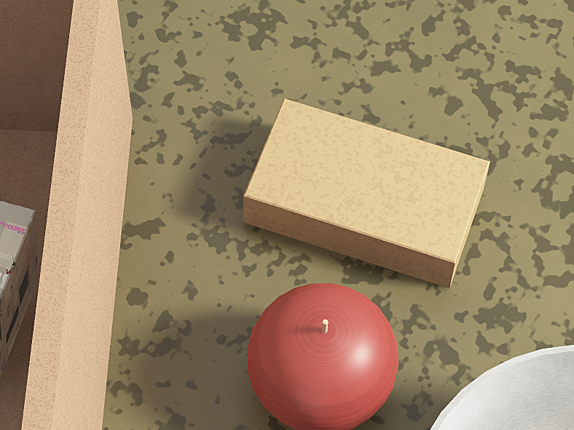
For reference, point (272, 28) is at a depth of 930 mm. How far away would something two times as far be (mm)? 1860 mm
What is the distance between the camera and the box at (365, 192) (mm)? 851 mm
